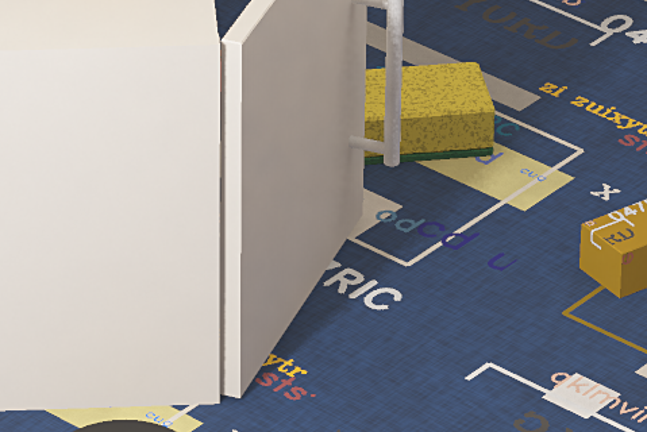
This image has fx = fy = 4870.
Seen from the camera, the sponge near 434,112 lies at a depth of 3.42 m.
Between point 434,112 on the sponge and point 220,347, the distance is 0.33 m.
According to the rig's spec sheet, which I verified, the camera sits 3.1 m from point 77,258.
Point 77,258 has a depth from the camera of 3.1 m.
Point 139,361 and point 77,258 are 0.09 m apart.
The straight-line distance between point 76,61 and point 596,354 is 0.43 m.
